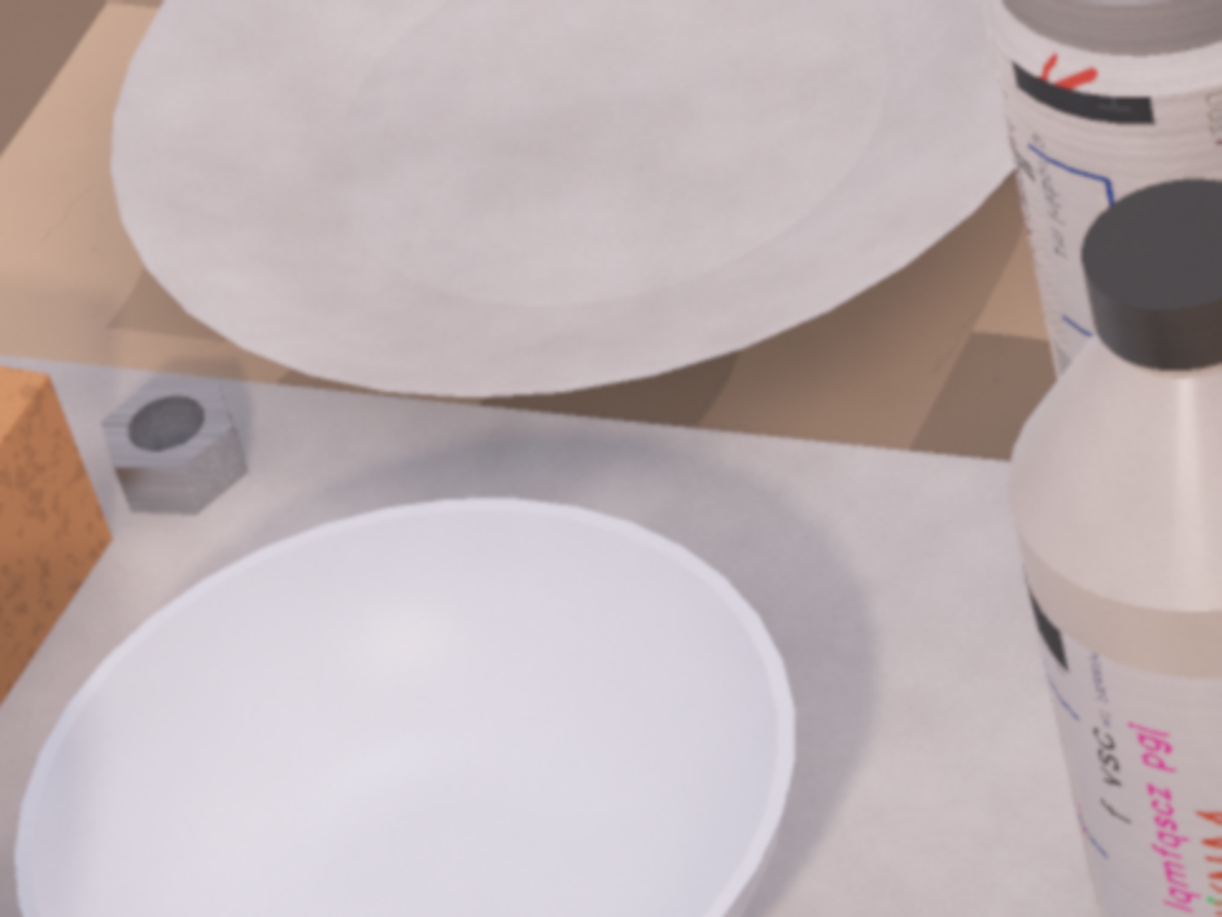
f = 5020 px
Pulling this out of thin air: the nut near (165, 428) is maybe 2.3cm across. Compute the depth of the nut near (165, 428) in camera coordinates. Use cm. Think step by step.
Real size ≈ 2.6 cm
Endpoints: (114, 467), (234, 427)
Size in the image = sqrt((234 - 114)^2 + (467 - 427)^2) = 126 px
Depth = focal length * real size / size in the image = 5020 * 2.6 / 126 = 103.6 cm
